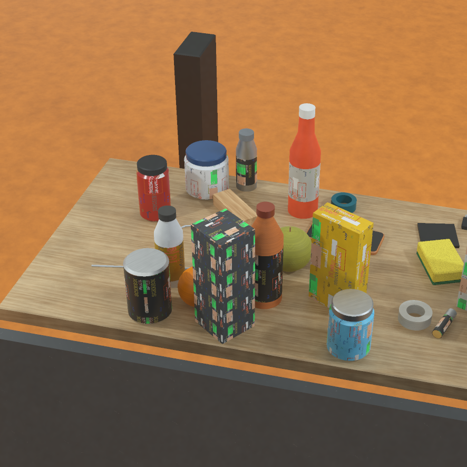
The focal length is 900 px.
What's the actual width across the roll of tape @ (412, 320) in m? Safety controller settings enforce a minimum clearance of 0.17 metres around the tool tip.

0.06 metres

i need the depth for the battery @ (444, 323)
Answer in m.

It's about 1.51 metres away.

